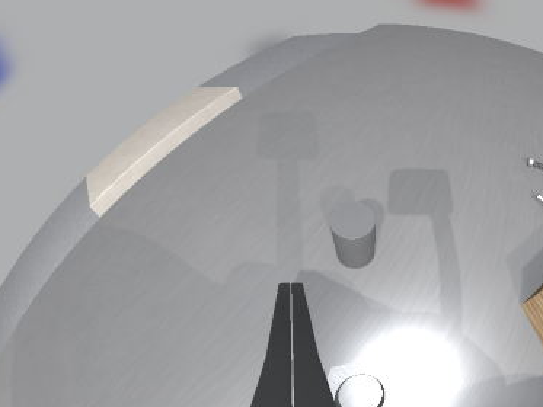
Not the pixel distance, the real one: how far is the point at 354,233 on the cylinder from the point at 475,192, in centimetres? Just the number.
12.6
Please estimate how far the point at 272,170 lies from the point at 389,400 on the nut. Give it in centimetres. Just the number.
21.9
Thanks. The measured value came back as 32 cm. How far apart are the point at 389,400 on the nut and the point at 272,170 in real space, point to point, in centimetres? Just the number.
32
